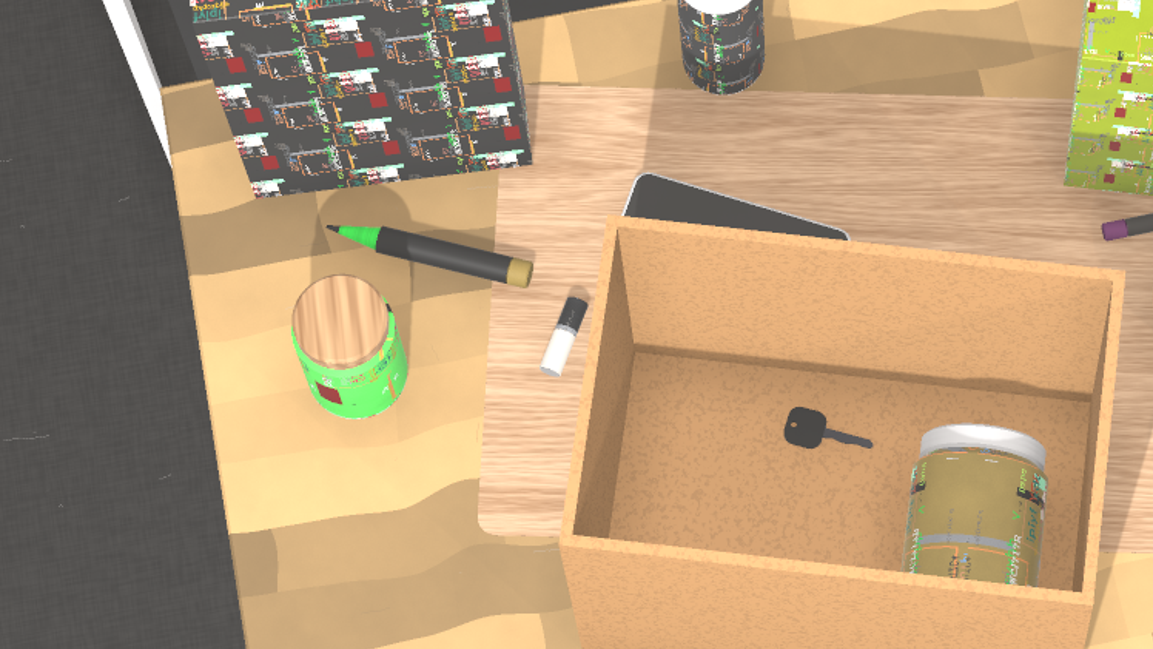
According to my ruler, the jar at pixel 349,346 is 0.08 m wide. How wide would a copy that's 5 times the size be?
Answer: 0.4 m
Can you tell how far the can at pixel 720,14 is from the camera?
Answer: 3.27 m
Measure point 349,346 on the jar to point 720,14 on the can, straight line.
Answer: 0.4 m
